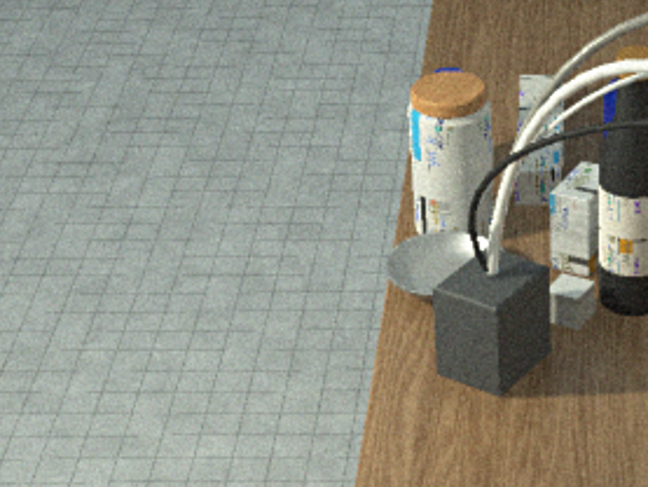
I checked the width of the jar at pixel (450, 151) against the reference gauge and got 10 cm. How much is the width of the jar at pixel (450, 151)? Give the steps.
Actual size: about 10.0 cm, as given
Answer: 10.0 cm
